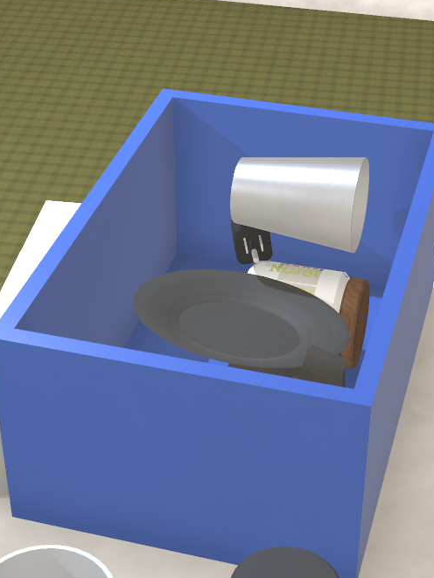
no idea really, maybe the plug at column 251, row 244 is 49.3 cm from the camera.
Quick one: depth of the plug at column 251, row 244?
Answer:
Maybe 105.7 cm.
